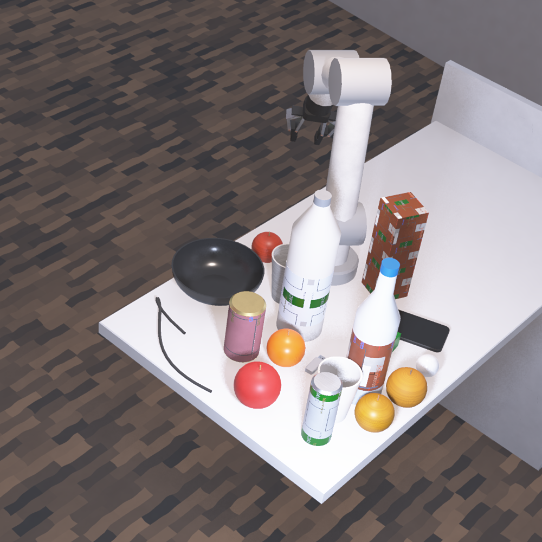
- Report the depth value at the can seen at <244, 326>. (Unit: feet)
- 6.7 feet.
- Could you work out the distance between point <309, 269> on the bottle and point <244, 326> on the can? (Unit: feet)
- 0.5 feet.
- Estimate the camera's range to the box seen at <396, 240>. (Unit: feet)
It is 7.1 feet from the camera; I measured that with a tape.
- 7.1 feet.
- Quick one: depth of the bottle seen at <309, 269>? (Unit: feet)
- 6.7 feet.
